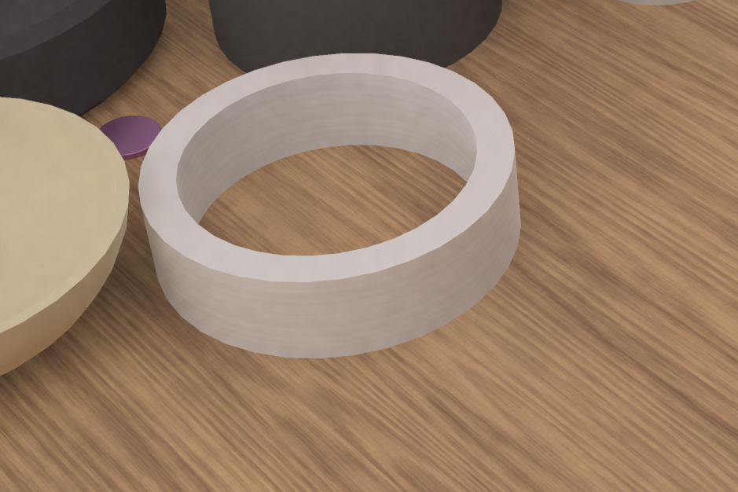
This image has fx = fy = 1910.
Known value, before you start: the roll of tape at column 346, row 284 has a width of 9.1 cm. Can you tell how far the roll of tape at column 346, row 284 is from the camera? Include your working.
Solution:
Actual span = 9.1 cm (your figure)
Edges: (145, 223), (517, 188)
Span in pixels = √((517 − 145)² + (223 − 188)²) = 374 px
Depth = focal length × actual span / span in pixels = 1910 × 9.1 / 374 = 46.5 cm
